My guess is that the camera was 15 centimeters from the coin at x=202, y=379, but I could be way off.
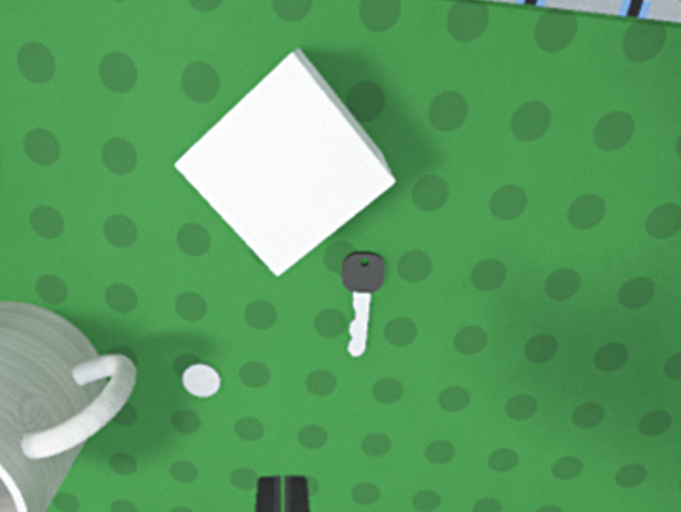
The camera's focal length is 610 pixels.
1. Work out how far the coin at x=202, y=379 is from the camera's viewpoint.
around 29.8 centimeters
